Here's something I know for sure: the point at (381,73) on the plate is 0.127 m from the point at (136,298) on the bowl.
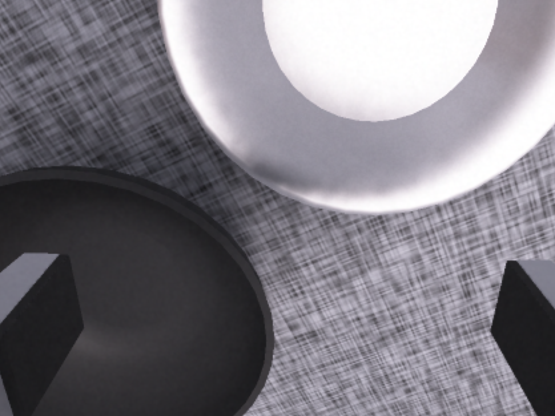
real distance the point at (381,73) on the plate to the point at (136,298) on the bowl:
0.127 m.
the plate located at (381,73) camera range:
0.163 m.
